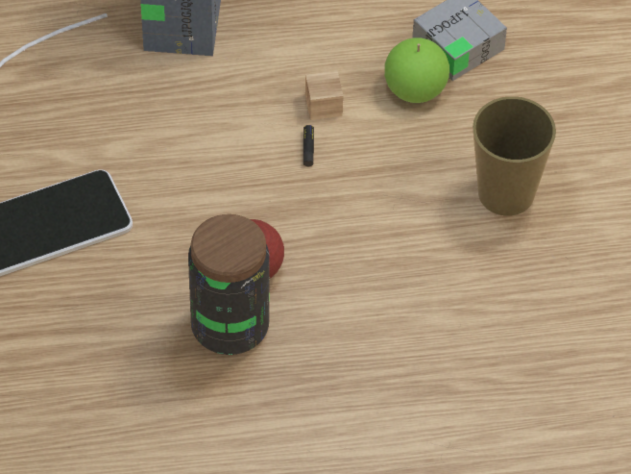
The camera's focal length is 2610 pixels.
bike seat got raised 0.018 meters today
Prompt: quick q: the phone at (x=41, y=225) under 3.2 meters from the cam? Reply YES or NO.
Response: YES.

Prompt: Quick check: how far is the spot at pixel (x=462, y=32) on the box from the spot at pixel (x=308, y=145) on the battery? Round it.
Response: Roughly 0.2 meters.

